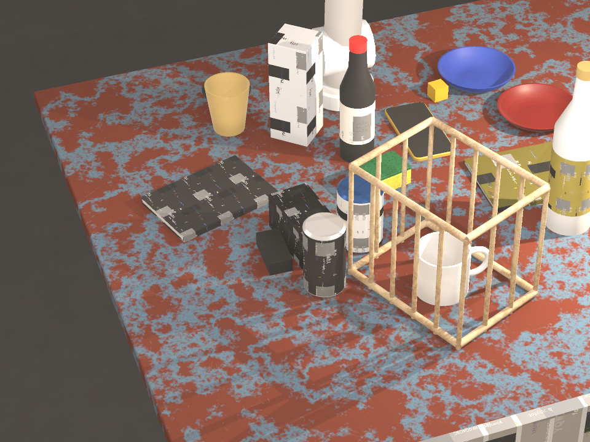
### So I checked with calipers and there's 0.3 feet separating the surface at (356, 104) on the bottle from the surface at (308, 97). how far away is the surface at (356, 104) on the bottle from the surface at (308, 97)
The stated value is 0.3 feet.

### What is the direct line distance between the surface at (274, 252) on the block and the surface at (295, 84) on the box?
Straight line: 1 foot.

